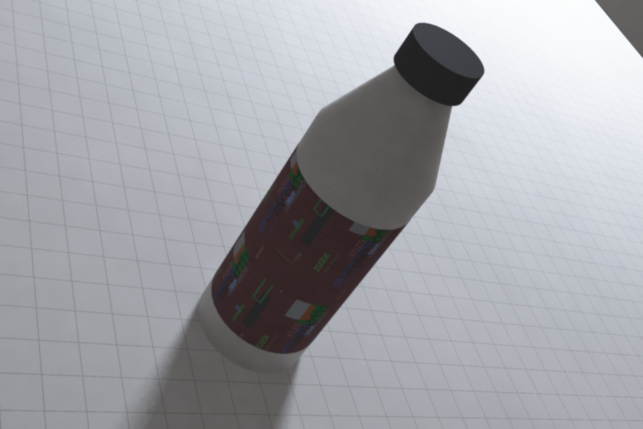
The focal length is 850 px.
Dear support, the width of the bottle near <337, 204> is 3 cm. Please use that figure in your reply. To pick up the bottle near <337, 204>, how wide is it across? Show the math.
Actual span ~ 3.0 cm (as stated)
So the width is 3.0 cm.
